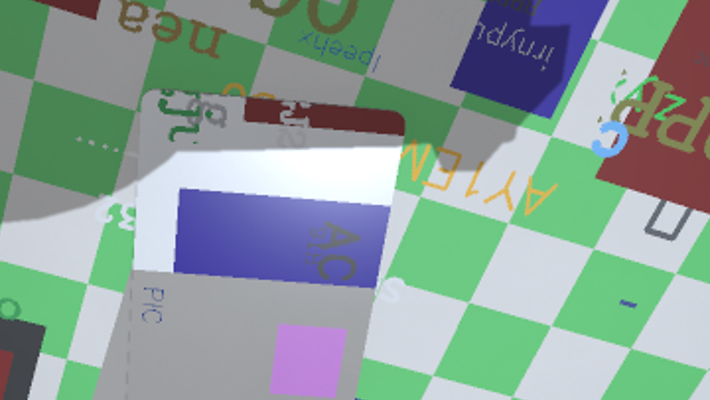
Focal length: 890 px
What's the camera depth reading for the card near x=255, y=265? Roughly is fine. Approximately 19cm.
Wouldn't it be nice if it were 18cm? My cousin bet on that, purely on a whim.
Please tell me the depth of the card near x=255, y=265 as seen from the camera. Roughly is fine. Looks like 19cm.
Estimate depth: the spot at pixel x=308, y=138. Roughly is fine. That's 18cm.
